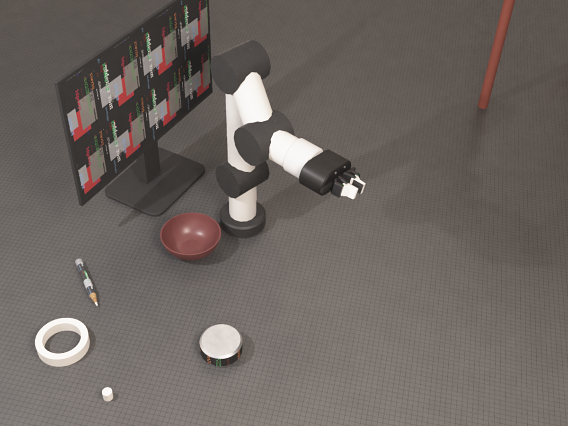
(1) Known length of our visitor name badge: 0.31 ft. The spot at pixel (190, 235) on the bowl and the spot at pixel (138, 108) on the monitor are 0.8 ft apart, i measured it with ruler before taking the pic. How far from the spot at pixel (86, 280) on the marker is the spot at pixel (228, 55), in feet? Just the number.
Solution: 1.5
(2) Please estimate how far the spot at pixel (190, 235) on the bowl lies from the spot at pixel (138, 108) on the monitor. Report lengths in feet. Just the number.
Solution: 0.8
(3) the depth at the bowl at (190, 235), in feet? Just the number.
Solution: 4.5
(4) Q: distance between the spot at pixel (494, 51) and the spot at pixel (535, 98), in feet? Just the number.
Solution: 0.7
